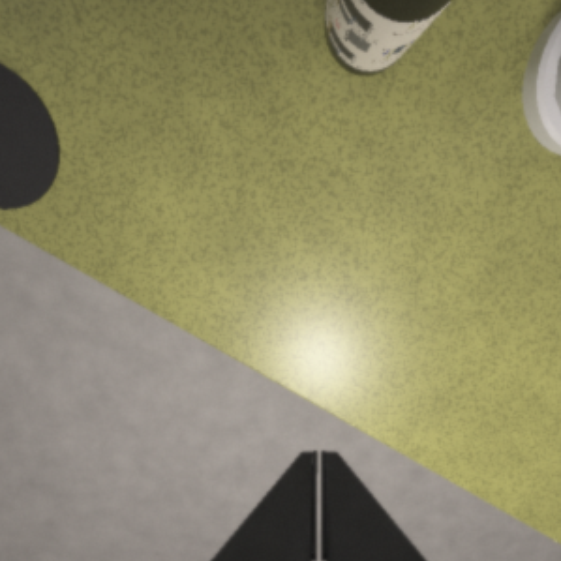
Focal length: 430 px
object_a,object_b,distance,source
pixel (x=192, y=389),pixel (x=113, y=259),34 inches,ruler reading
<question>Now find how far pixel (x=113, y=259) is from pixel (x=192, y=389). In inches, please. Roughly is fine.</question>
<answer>No need to estimate: it's 34 inches.</answer>
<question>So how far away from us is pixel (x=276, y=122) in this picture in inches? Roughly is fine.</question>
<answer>That's 13 inches.</answer>
